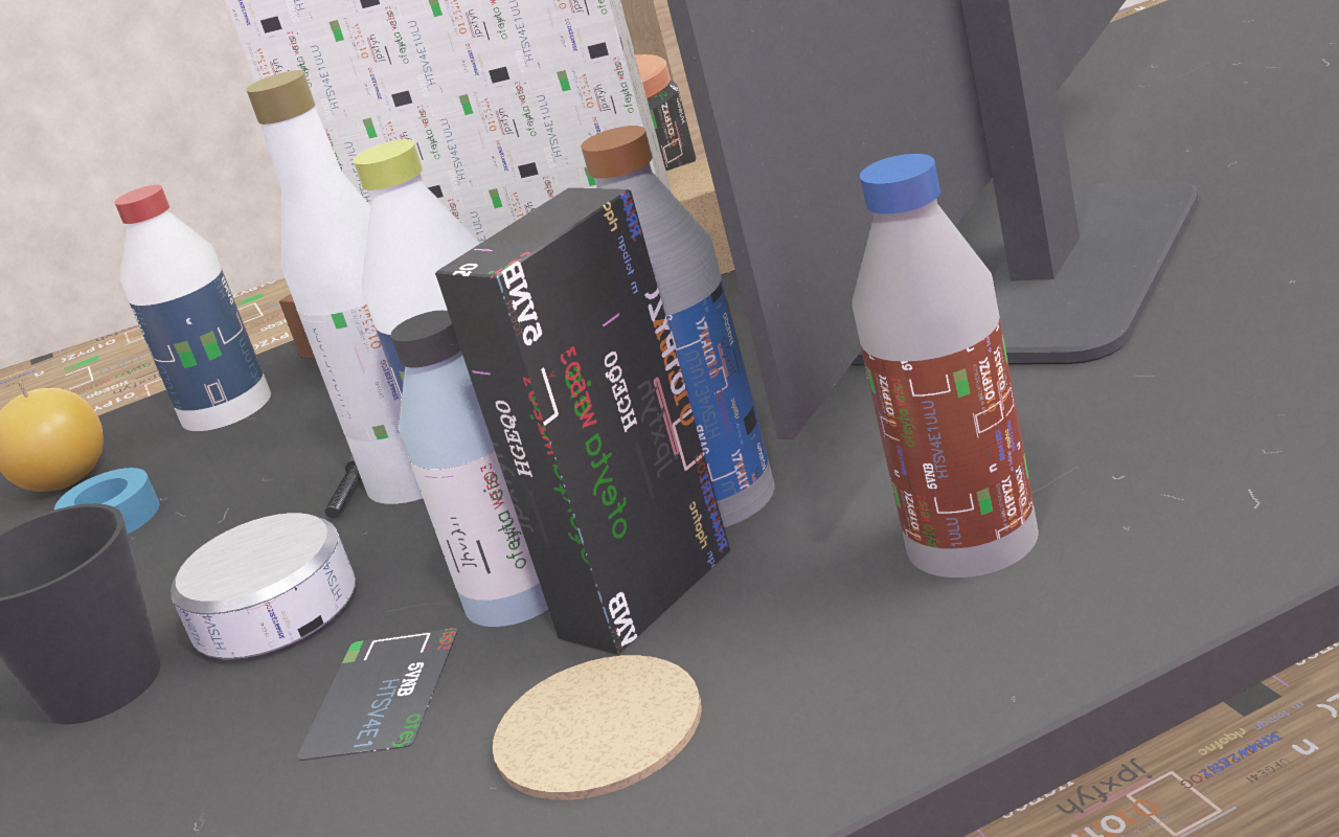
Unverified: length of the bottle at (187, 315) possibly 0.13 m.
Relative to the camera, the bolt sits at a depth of 0.94 m.
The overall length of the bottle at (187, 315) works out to 0.156 m.
